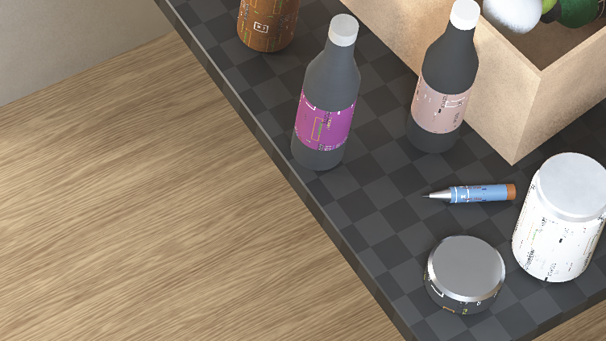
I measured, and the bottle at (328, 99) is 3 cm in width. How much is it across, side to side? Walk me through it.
Actual size = 3.0 cm, as given
So the width is 3.0 cm.
